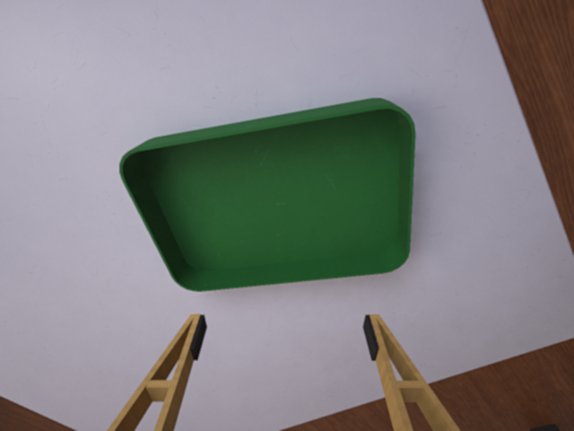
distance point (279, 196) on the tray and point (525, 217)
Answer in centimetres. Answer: 25.3
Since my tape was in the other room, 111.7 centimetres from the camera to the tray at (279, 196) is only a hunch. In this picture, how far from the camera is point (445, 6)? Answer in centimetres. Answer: 20.4
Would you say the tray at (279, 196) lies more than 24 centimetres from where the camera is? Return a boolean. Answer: True
